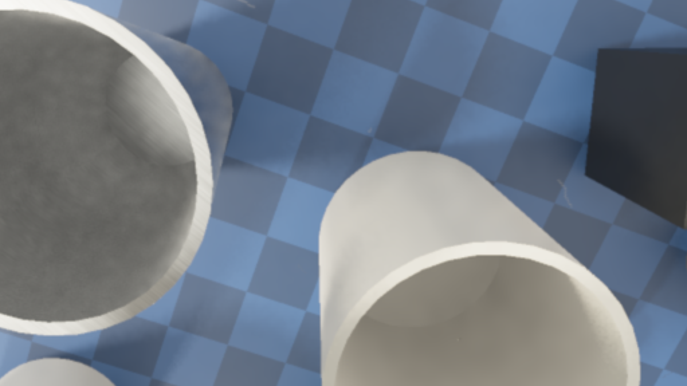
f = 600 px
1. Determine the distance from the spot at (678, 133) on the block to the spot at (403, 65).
approx. 9.4 cm
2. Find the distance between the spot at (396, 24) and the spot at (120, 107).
approx. 10.7 cm
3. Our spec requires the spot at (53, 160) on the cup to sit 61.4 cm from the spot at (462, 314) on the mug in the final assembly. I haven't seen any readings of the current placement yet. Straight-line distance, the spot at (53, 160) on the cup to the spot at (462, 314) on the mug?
approx. 16.4 cm
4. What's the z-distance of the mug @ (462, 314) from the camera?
approx. 24.9 cm
